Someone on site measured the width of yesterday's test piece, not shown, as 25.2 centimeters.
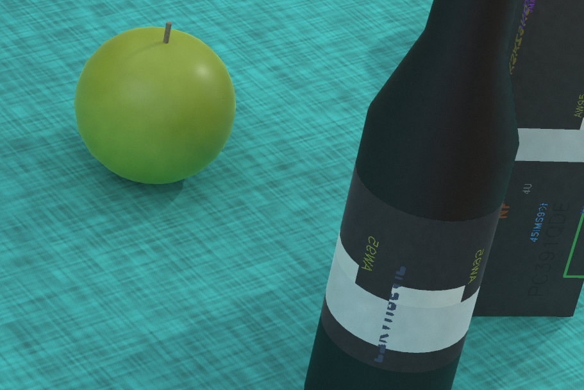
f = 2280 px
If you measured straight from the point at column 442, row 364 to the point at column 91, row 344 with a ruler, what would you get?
approximately 14.9 centimeters
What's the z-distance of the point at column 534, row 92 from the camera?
approximately 95 centimeters
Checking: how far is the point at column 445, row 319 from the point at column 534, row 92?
approximately 11.2 centimeters
